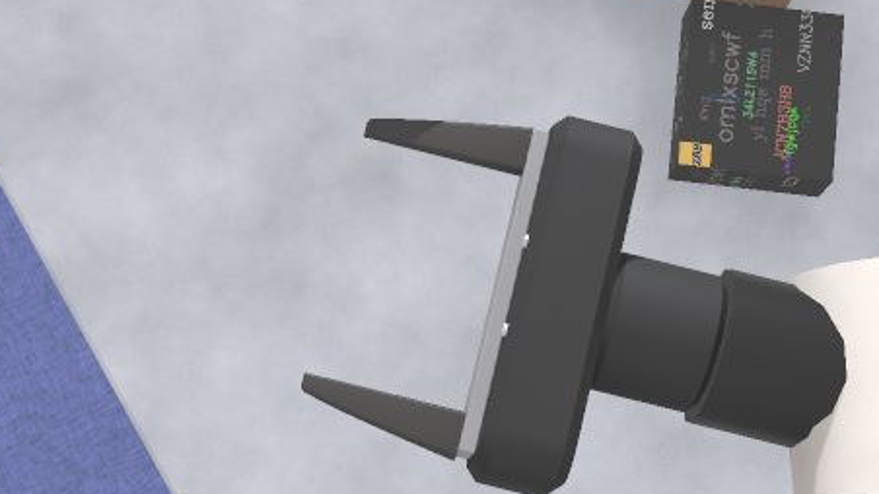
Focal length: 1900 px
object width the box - 0.072 meters
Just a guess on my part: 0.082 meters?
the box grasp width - 0.072 meters
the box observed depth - 0.864 meters
